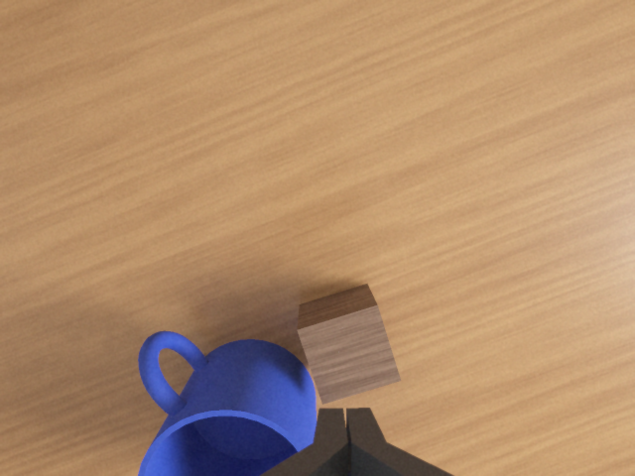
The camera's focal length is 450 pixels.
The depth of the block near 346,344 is 25 centimetres.
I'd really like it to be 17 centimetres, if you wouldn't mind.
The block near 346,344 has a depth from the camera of 25 centimetres.
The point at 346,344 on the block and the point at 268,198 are 10.2 centimetres apart.
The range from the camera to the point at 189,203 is 28.4 centimetres.
